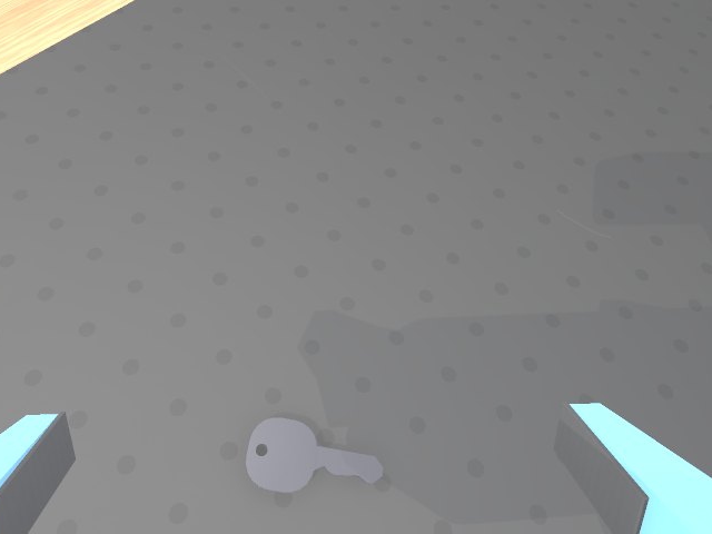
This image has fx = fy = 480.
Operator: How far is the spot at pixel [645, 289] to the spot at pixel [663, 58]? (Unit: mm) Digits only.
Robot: 179
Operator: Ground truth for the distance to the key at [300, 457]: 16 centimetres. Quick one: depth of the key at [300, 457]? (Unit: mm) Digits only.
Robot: 160
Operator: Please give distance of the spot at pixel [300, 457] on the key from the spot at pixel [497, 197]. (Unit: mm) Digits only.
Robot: 152
